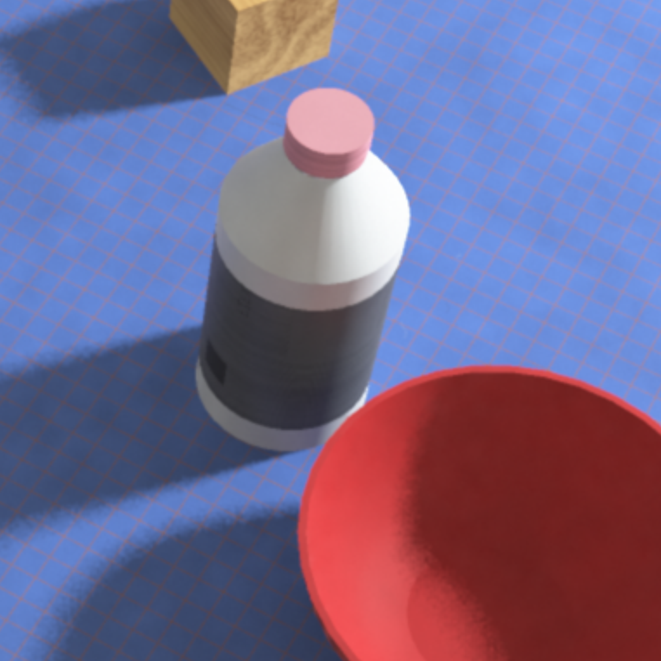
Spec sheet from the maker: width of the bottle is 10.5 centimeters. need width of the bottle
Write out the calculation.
True size = 10.5 cm, as given
No estimate is needed, so the answer is 10.5 cm.
